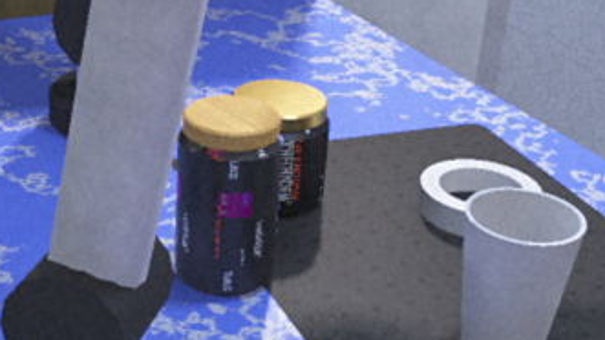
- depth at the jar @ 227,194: 82.9 centimeters.
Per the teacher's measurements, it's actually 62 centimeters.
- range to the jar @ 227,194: 62 centimeters.
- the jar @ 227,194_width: 5.5 centimeters.
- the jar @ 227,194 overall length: 11 centimeters.
